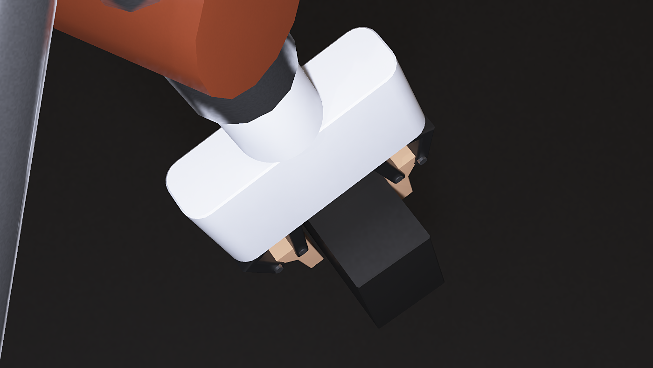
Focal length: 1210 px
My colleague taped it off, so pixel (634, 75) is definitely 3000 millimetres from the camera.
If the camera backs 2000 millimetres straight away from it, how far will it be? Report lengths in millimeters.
5000 millimetres.
